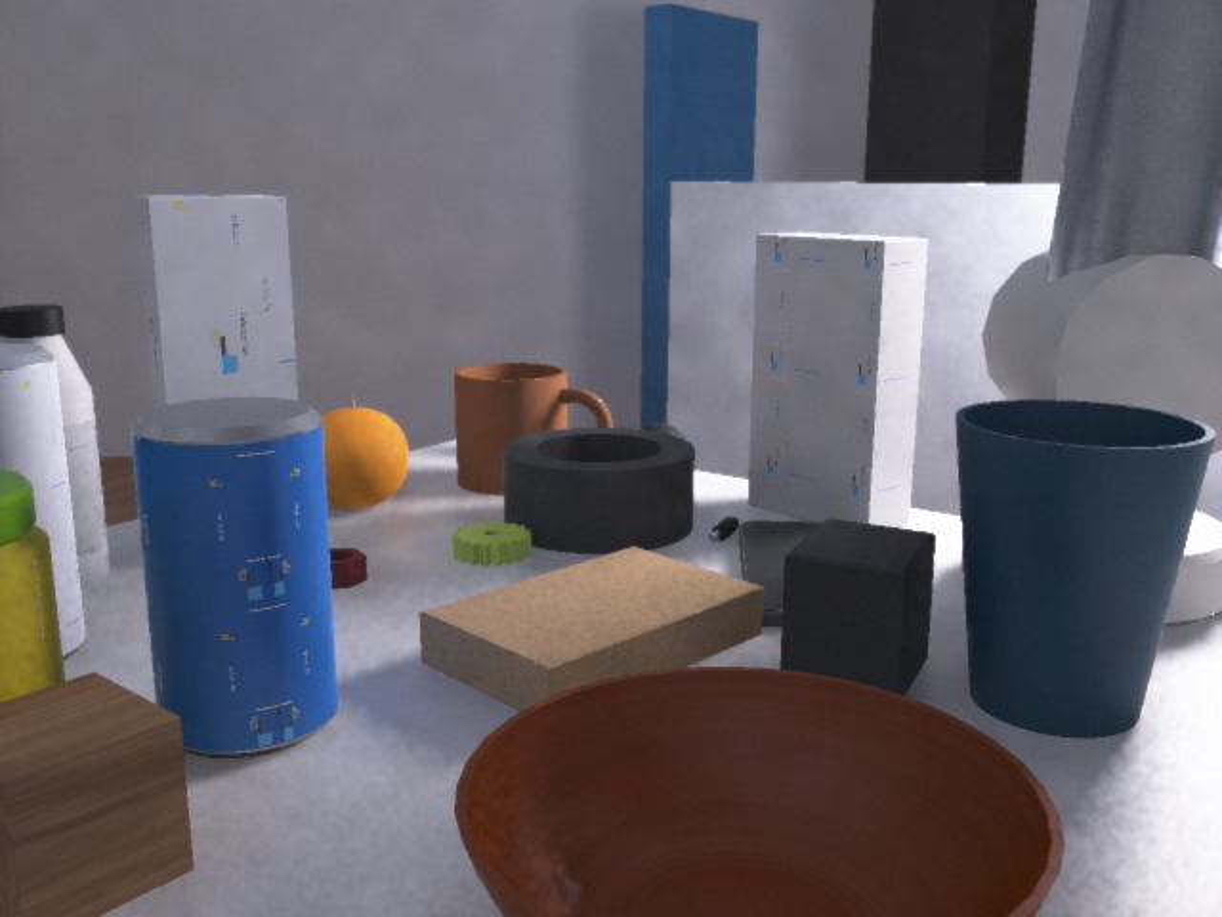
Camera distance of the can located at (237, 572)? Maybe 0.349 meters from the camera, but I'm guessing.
approx. 0.404 meters
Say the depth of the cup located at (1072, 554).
approx. 0.418 meters
